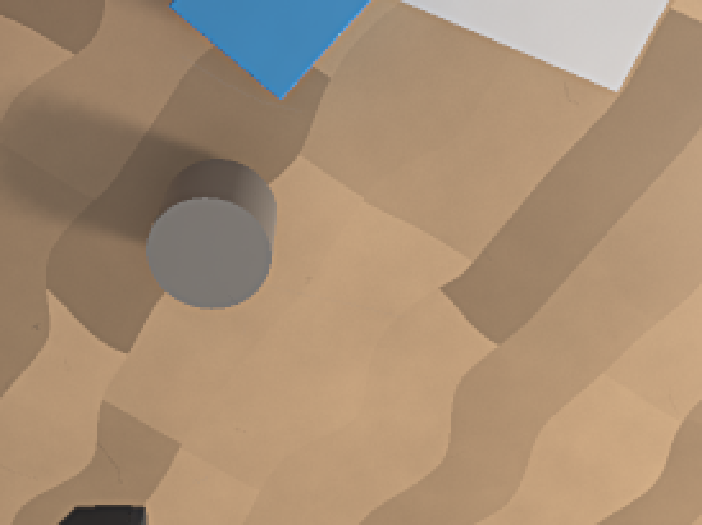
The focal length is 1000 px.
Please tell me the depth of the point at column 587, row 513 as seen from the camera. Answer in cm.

41.6 cm, roughly.

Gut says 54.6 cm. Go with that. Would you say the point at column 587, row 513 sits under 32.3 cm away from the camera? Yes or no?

No

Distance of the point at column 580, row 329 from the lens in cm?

Its depth is about 37.6 cm.

